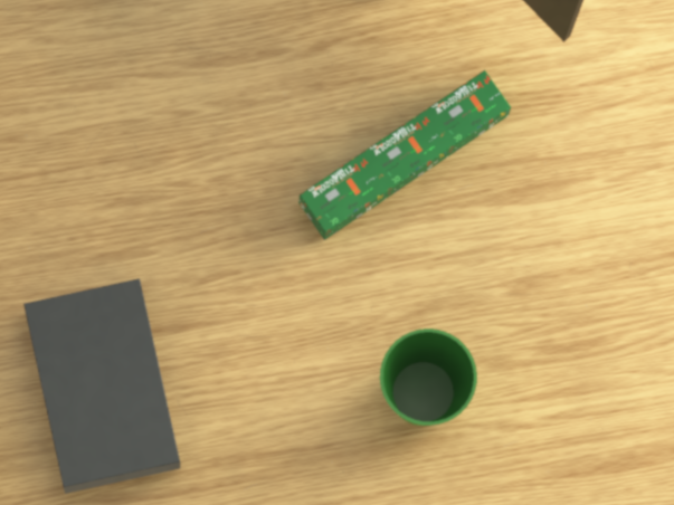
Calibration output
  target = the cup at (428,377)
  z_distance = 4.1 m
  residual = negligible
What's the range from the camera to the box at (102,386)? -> 4 m
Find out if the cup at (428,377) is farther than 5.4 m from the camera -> no
